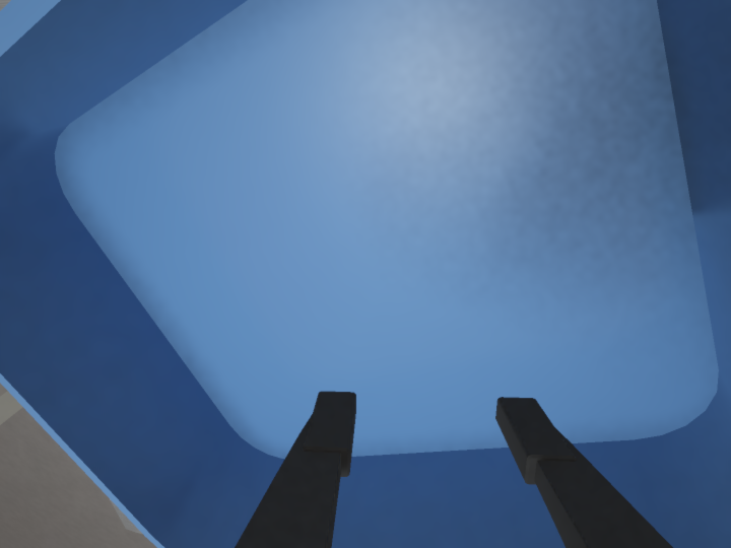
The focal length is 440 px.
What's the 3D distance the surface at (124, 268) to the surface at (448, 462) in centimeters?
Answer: 23 centimeters
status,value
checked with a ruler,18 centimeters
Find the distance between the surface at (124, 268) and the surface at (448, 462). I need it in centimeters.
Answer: 18 centimeters
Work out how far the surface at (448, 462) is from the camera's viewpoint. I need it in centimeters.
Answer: 20 centimeters
